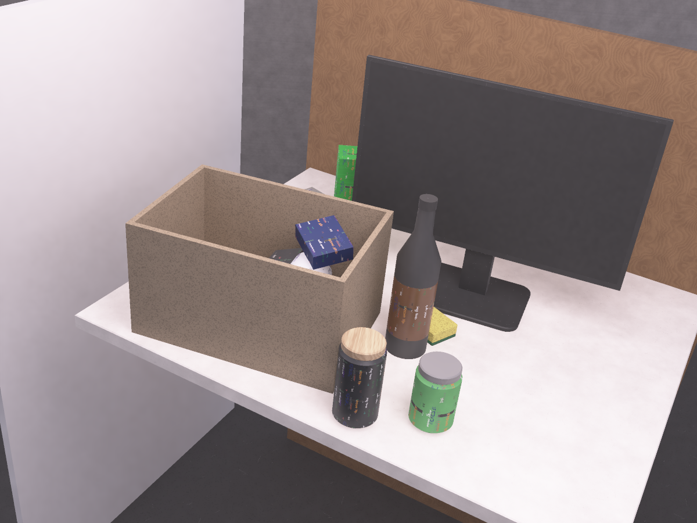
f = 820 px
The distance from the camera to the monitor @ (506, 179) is 4.9 feet.
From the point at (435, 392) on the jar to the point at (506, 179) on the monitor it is 1.5 feet.
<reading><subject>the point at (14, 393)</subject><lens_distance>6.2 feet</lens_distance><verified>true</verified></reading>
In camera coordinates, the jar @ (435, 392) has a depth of 4.4 feet.
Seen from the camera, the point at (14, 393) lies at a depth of 6.2 feet.
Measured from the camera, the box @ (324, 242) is 5 feet away.
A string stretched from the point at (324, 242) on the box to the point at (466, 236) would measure 1.1 feet.
